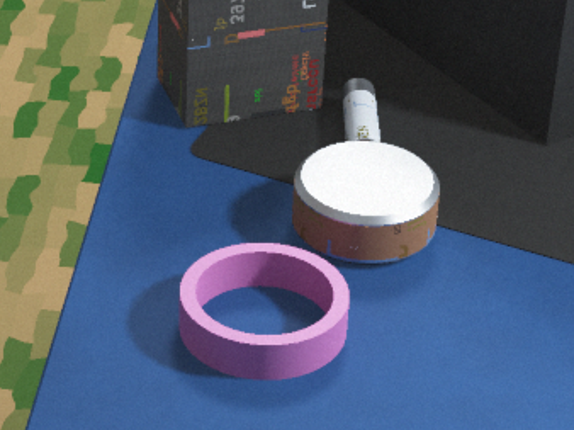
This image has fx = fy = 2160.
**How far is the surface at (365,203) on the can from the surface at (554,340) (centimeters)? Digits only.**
13.4

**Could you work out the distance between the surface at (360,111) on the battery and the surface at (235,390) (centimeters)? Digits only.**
26

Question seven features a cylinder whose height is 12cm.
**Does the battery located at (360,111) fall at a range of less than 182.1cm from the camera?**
Yes

